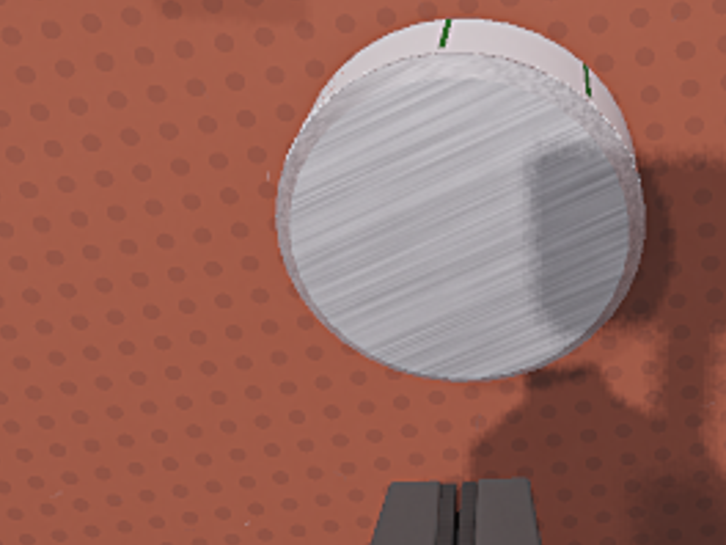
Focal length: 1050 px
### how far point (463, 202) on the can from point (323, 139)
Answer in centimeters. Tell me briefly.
About 3.4 centimeters.

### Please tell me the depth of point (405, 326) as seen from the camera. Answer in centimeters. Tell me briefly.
Depth: 25.3 centimeters.

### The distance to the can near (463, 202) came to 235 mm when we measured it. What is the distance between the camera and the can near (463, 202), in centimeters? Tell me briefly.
23.5 centimeters.

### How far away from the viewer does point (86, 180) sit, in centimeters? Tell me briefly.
Depth: 28.7 centimeters.

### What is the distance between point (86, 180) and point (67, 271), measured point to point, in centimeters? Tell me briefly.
Straight line: 2.8 centimeters.

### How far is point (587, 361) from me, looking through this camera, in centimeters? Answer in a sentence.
The depth is 29.3 centimeters.

